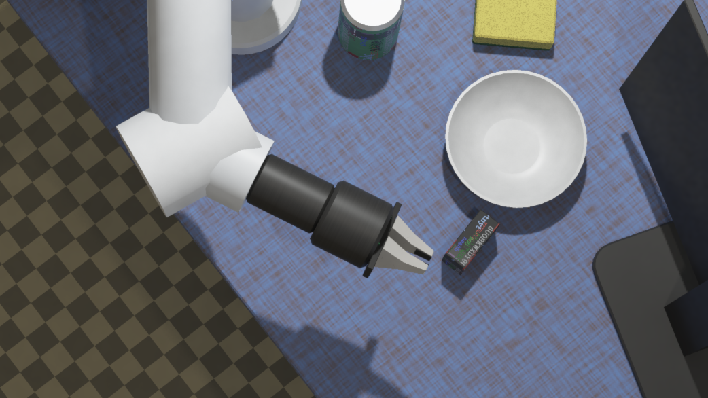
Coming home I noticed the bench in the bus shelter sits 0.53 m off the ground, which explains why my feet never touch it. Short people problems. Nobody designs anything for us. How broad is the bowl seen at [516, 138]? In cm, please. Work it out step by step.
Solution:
Distance from the camera: about 185.0 cm
Endpoints: (466, 89), (565, 188)
Size in pixels = sqrt((565 - 466)^2 + (188 - 89)^2) = 140 px
Focal length: about 1750 px
Actual size = distance from the camera * size in pixels / focal length = 185.0 * 140 / 1750 = 14.8 cm
